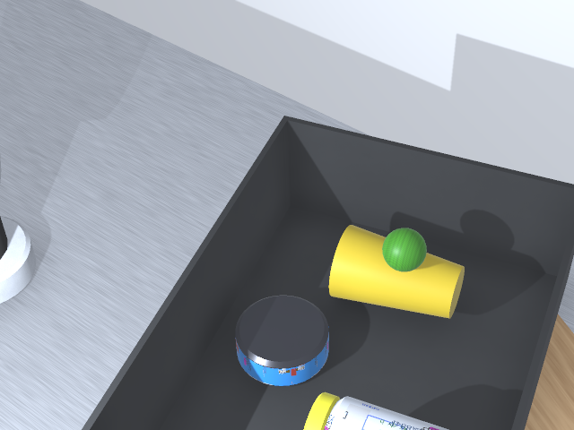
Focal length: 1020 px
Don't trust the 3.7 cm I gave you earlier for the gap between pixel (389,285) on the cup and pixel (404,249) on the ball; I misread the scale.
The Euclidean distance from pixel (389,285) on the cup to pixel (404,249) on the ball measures 5 cm.
